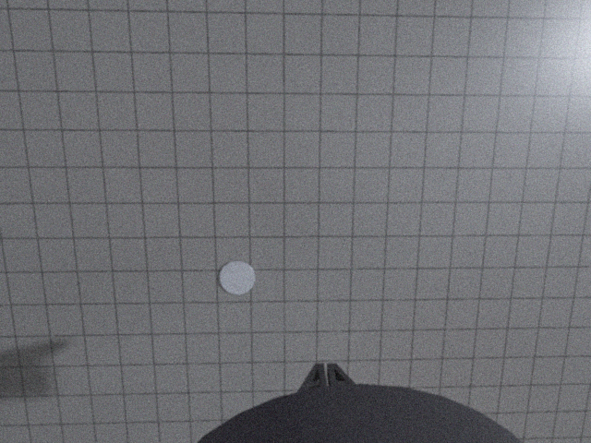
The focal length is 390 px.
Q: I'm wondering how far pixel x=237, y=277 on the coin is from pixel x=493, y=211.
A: 17.9 cm
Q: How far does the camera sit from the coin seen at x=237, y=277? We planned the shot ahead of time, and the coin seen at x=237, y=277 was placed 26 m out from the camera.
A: Roughly 26.3 cm. The 26 m figure must have the wrong number or unit.
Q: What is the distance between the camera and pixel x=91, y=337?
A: 26.9 cm
